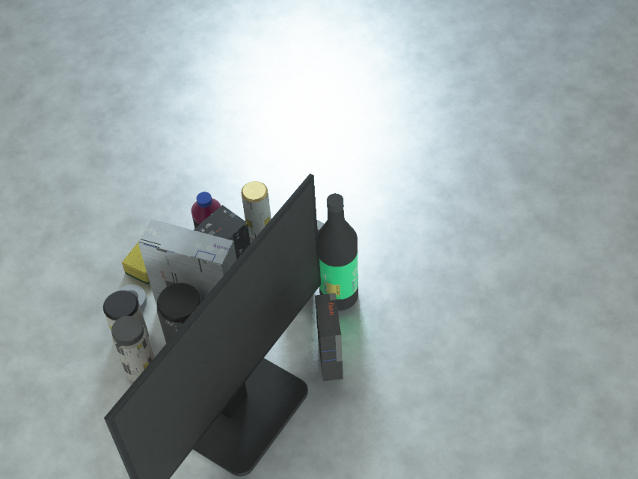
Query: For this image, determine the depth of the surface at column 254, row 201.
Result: 2.14 meters
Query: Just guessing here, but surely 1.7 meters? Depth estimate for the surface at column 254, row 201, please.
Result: 2.14 meters
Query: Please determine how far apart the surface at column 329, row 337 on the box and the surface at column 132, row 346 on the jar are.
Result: 0.35 meters
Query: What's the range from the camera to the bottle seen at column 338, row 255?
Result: 1.99 meters
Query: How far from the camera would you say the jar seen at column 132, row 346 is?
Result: 1.96 meters
